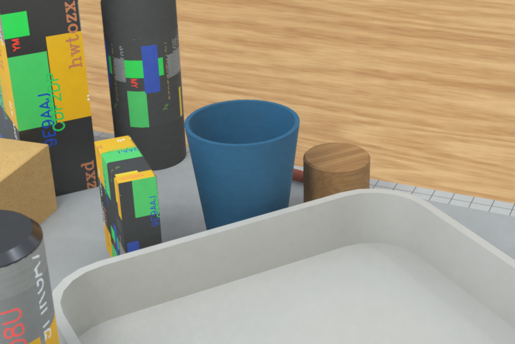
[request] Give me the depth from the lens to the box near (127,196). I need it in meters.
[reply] 0.593 m
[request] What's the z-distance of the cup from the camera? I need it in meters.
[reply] 0.625 m
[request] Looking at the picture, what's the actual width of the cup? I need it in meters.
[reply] 0.071 m
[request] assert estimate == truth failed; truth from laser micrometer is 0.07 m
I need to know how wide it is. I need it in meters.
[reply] 0.07 m
